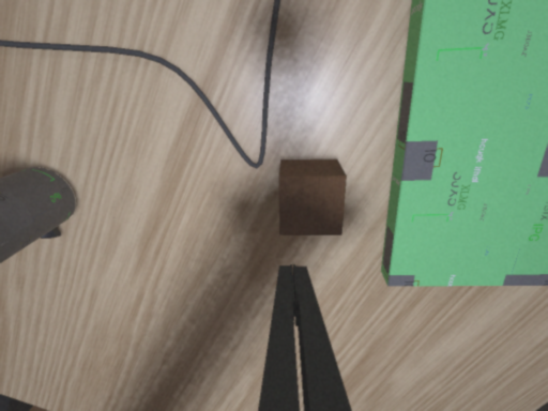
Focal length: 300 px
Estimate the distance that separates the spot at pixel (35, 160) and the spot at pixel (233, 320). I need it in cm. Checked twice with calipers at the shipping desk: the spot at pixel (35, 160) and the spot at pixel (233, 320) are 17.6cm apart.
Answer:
17.6cm
